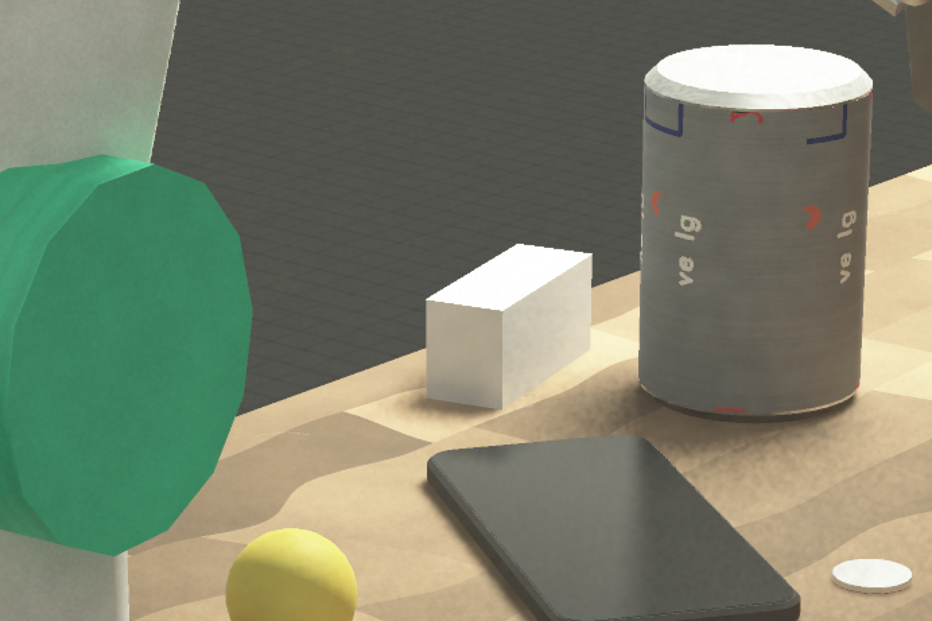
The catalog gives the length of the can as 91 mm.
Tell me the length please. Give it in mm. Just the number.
91

